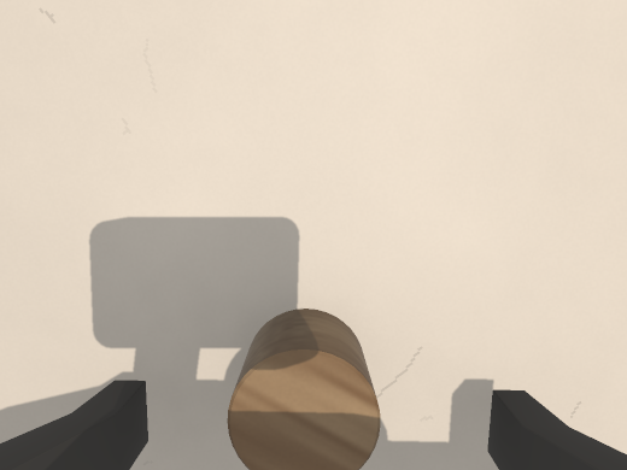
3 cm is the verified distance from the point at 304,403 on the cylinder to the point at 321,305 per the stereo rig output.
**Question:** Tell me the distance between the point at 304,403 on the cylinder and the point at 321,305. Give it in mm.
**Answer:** 30

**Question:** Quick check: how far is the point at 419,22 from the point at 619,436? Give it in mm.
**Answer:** 111

